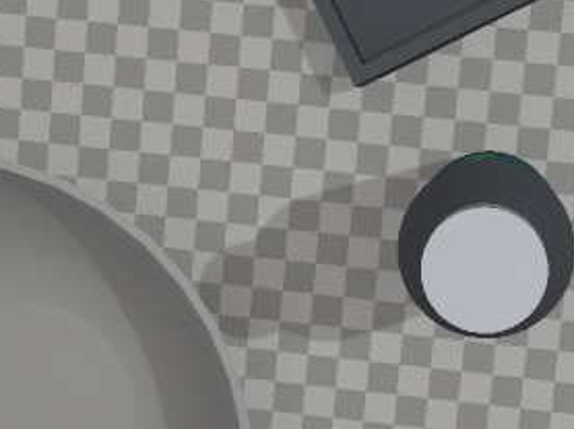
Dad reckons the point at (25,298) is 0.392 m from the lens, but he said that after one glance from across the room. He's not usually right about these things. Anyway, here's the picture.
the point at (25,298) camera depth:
0.429 m
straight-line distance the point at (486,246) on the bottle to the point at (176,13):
0.182 m
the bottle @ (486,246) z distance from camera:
0.273 m
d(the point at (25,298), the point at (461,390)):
0.158 m
